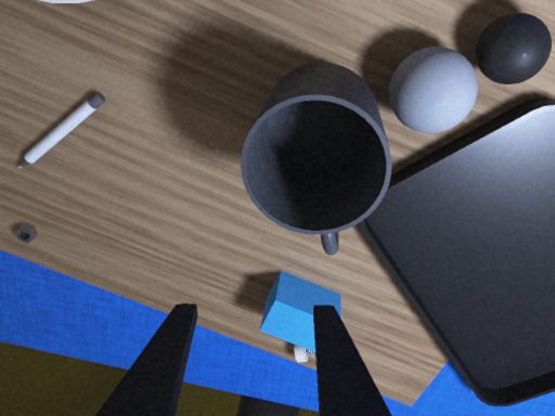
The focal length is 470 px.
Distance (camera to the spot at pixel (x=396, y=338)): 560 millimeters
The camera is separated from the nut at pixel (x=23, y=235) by 549 millimeters.
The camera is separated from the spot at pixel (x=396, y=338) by 560 millimeters.
